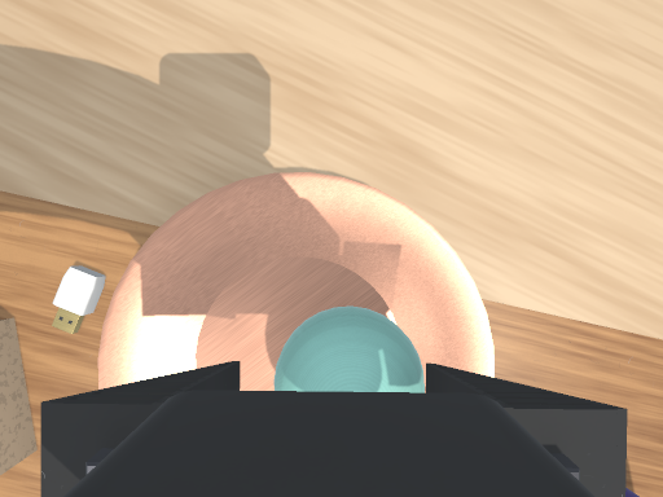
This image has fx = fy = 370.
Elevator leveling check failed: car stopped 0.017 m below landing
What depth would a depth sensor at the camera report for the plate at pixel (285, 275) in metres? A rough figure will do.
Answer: 0.2 m
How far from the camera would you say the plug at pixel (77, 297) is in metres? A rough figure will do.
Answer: 0.19 m
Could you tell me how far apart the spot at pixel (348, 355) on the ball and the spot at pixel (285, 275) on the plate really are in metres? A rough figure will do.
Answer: 0.07 m
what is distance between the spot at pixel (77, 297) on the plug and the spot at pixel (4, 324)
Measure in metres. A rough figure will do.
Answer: 0.04 m
